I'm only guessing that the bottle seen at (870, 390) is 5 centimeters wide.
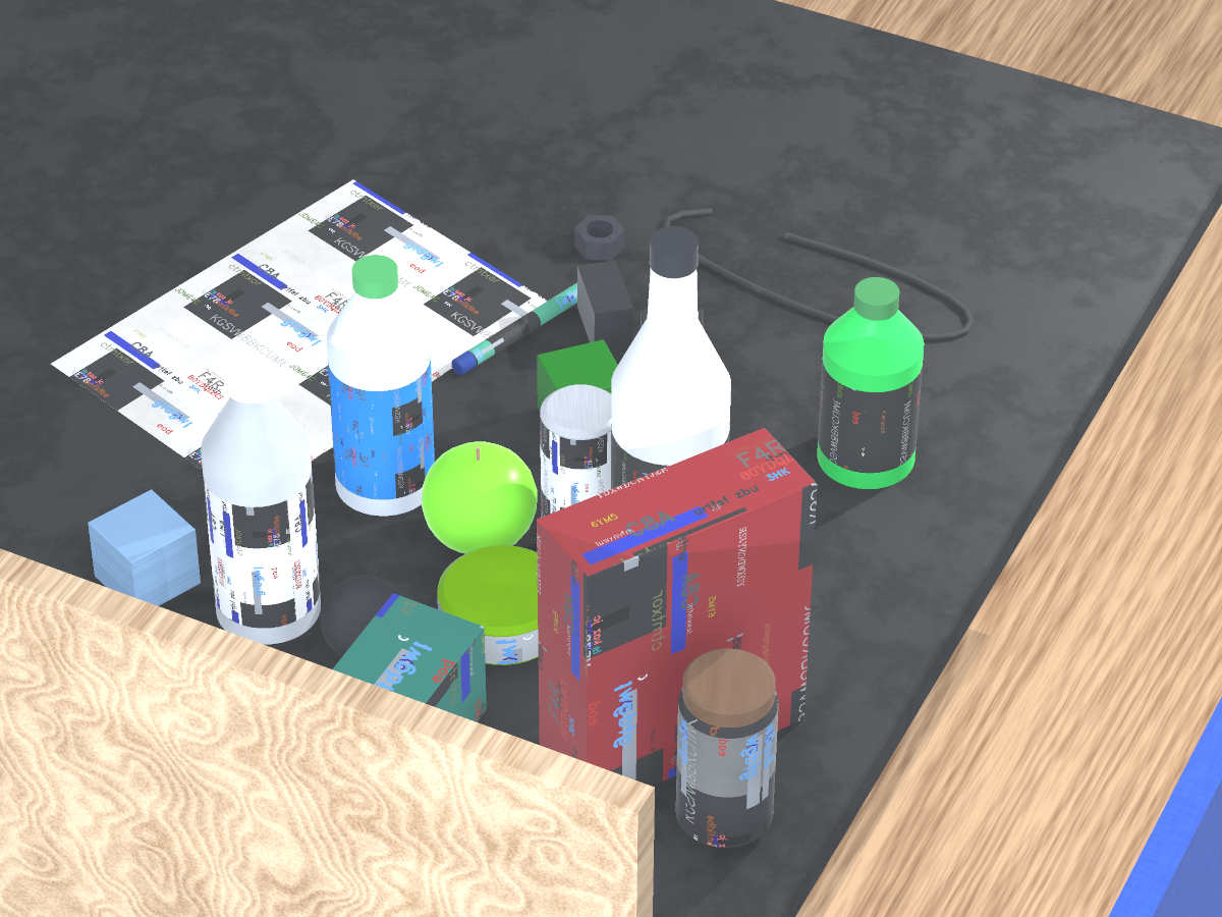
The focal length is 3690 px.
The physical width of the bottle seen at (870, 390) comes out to 7 centimeters.
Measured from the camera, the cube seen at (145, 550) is 242 centimeters away.
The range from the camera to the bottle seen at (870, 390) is 248 centimeters.
